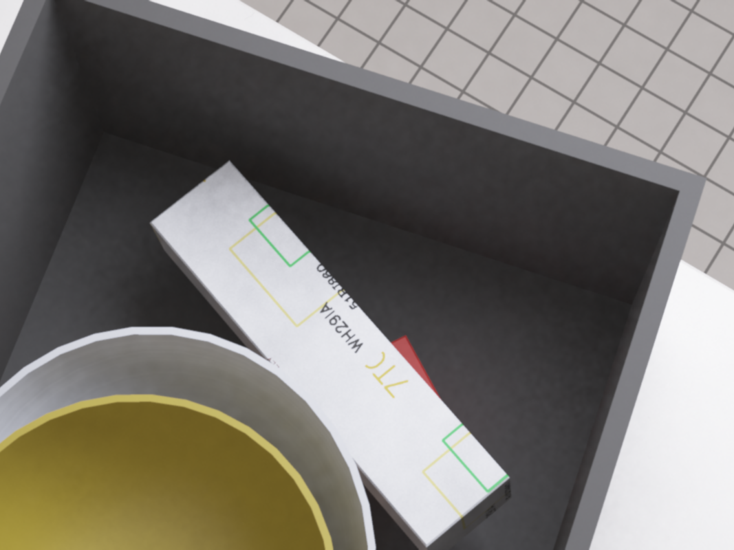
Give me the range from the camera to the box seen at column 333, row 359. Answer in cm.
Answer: approximately 87.8 centimetres
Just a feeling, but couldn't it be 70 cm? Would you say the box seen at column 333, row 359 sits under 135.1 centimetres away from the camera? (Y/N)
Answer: Y
